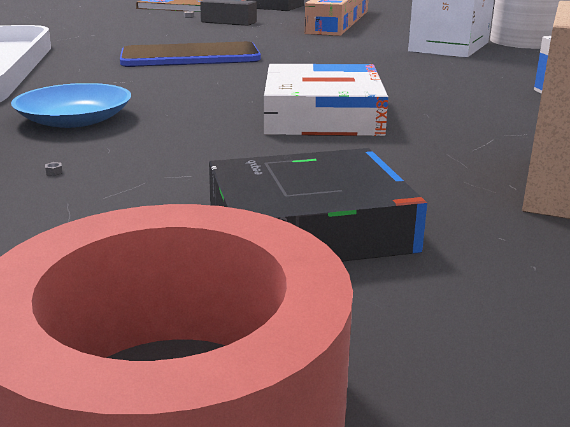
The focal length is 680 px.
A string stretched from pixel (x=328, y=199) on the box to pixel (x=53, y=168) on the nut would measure 18 cm.
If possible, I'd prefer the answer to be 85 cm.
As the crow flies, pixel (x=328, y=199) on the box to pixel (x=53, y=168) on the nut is 18 cm.
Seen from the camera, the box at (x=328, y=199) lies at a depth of 32 cm.
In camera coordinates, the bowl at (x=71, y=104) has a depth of 53 cm.
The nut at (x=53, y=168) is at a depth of 41 cm.
